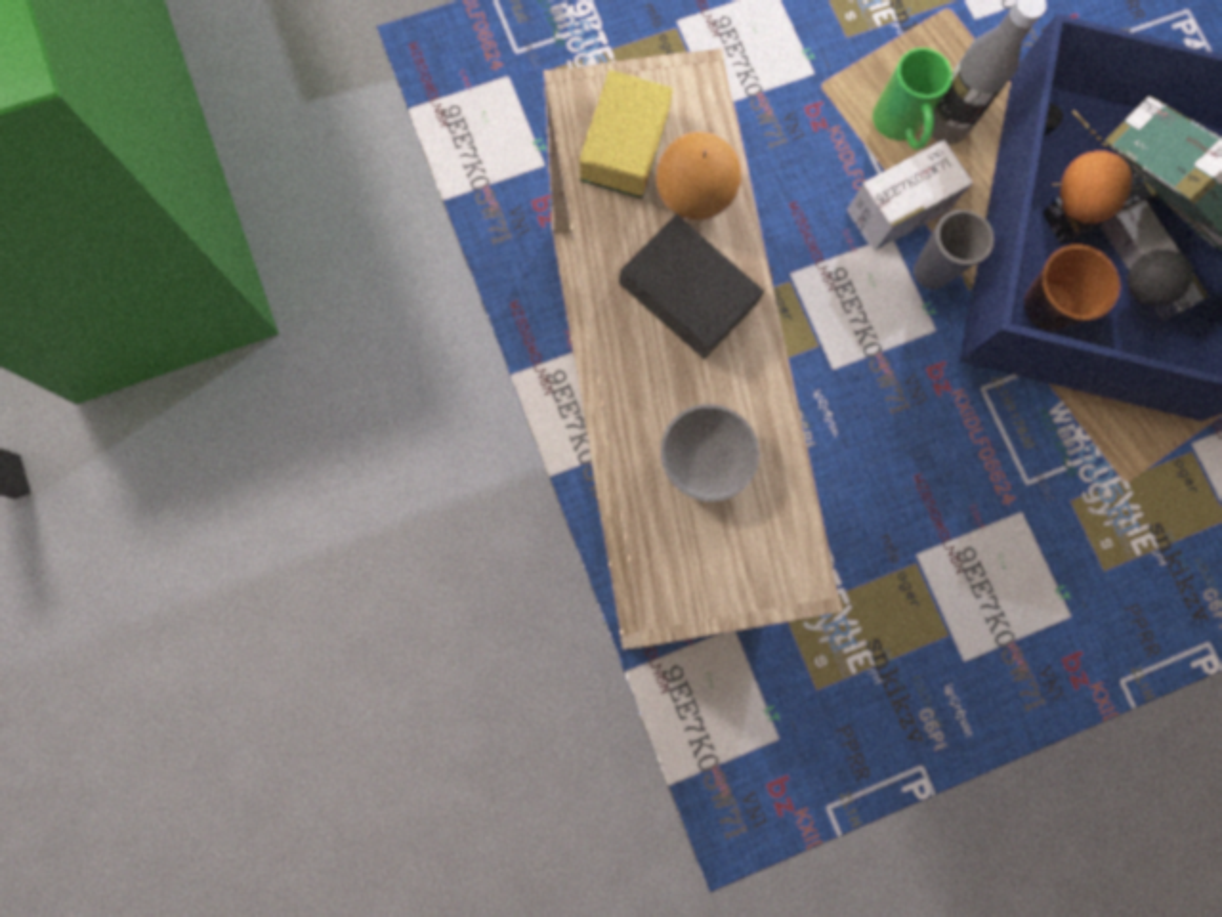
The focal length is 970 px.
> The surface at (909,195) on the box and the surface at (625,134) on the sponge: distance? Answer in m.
0.469 m
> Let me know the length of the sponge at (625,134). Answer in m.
0.096 m
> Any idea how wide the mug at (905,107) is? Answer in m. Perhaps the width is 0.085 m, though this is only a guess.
0.061 m
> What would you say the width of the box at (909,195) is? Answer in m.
0.074 m
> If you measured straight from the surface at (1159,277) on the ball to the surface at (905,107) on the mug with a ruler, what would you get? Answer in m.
0.35 m
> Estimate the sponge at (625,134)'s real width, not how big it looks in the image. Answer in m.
0.059 m
